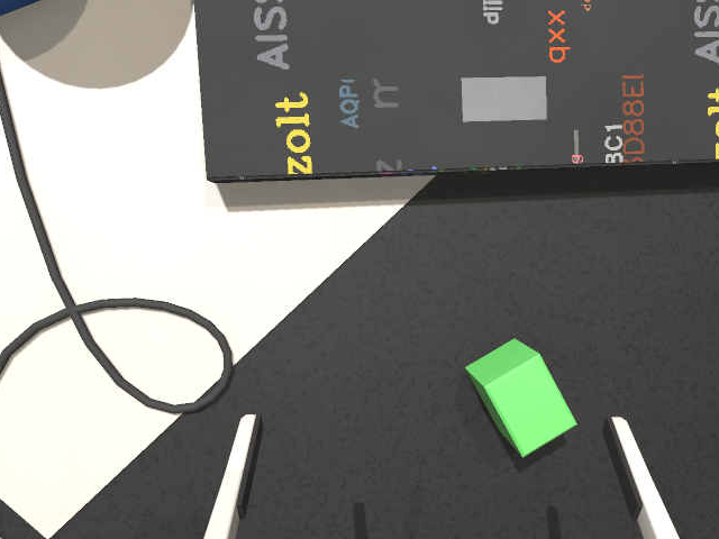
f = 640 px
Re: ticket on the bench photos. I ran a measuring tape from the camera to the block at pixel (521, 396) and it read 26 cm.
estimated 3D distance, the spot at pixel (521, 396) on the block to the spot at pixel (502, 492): 7 cm
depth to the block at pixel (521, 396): 26 cm
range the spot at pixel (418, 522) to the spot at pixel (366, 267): 12 cm
